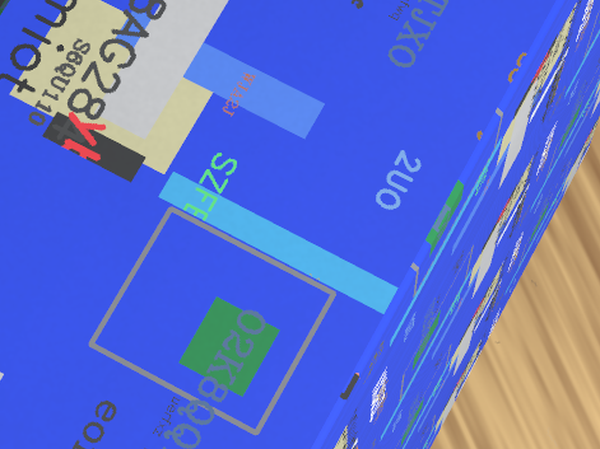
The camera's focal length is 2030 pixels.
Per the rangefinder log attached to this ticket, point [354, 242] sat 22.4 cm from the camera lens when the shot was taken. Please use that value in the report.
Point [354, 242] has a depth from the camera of 22.4 cm.
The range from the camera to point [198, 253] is 22.4 cm.
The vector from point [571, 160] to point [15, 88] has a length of 20.4 cm.
